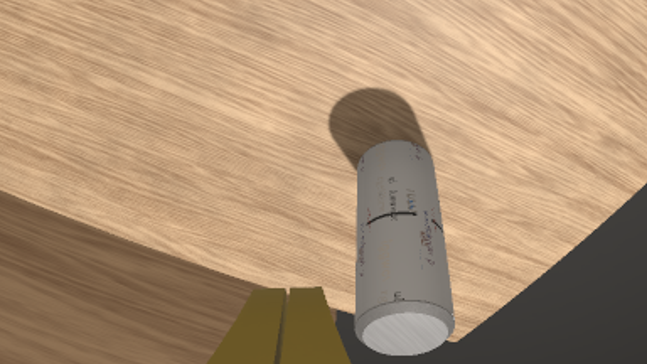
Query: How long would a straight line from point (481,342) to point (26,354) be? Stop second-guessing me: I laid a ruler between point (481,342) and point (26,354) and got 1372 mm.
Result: 1372 mm
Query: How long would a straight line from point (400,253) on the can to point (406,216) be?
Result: 21 mm
